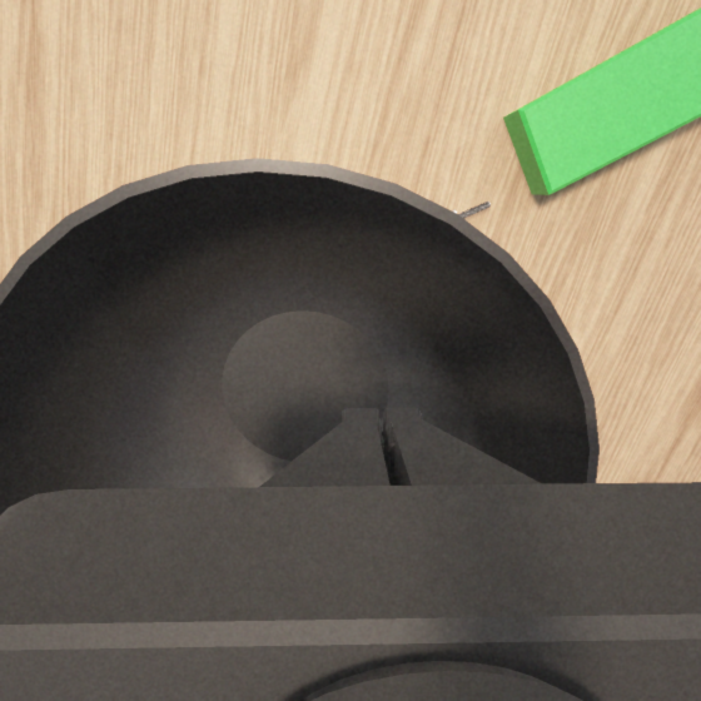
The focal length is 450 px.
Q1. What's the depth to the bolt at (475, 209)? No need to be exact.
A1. 19 cm

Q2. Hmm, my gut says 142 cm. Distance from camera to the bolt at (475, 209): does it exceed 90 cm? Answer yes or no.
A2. No

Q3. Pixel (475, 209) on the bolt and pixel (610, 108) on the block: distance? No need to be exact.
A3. 6 cm

